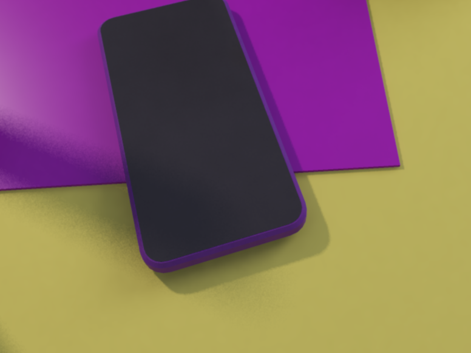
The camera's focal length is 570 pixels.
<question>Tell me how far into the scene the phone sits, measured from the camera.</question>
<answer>24.7 cm</answer>
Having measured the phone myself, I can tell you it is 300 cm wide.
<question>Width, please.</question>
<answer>It looks closer to 6.7 cm, so I'd double-check that 300 cm.</answer>
